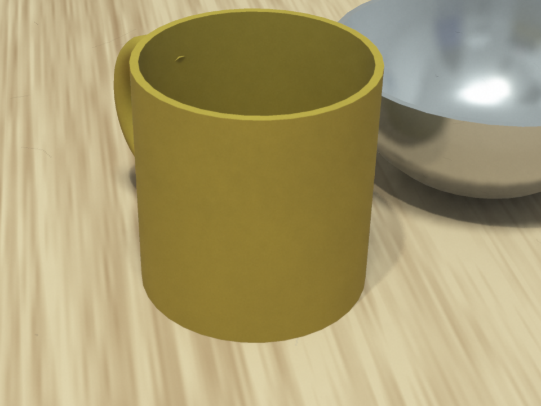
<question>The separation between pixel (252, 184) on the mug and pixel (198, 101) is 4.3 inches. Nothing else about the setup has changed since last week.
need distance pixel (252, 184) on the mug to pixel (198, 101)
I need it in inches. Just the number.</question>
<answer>4.3</answer>
